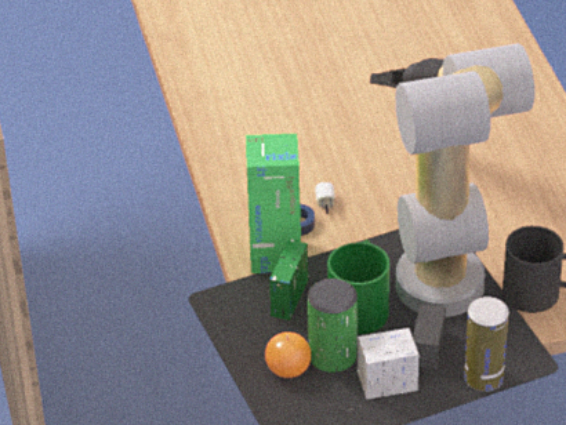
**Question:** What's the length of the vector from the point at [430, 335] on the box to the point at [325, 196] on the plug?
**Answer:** approx. 0.34 m

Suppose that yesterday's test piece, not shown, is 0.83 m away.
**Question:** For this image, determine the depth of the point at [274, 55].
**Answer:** approx. 3.32 m

